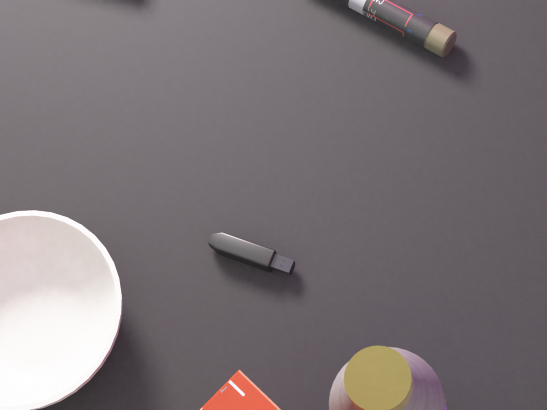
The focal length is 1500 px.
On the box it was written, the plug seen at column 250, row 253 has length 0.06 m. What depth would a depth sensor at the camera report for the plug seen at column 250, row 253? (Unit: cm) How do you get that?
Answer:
True size = 6.0 cm, as given
Edge pixels: (209, 239), (293, 268)
Apparent size = √((293 − 209)² + (268 − 239)²) = 89 px
Depth = focal length × true size / apparent size = 1500 × 6.0 / 89 = 101.1 cm
